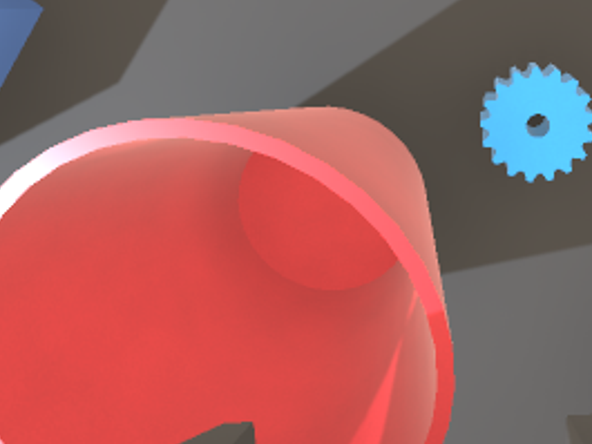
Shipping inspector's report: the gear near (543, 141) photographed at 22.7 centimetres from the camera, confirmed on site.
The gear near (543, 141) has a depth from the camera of 22.7 centimetres.
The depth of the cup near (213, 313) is 24.7 centimetres.
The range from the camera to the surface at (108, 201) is 19.5 centimetres.
